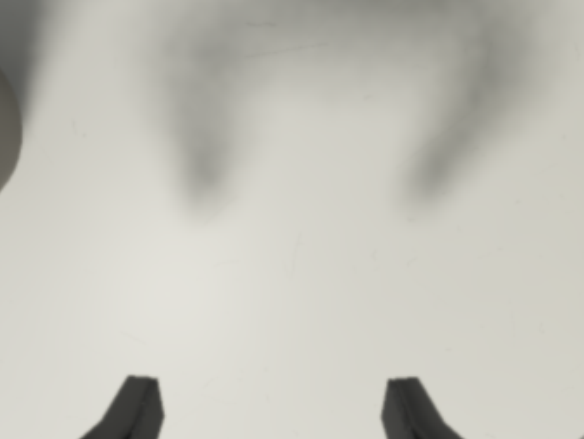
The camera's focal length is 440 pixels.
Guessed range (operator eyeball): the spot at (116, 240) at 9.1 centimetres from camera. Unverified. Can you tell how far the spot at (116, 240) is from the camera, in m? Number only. 0.154
